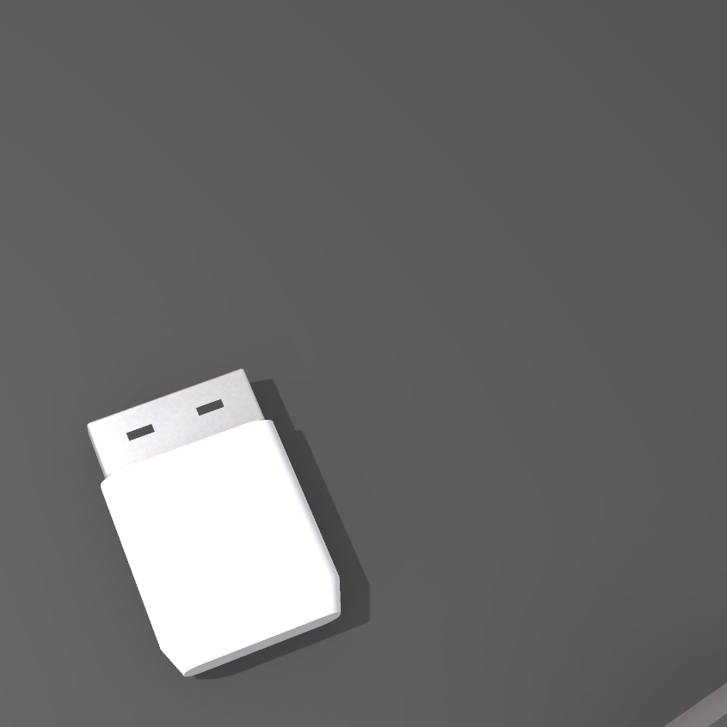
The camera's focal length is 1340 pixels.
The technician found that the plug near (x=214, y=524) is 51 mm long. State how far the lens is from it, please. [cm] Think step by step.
Real size = 5.1 cm (as stated)
Endpoints: (168, 394), (262, 648)
Size in pixels = sqrt((262 - 168)**2 + (648 - 394)**2) = 271 px
Depth = focal length * real size / size in pixels = 1340 * 5.1 / 271 = 25.2 cm
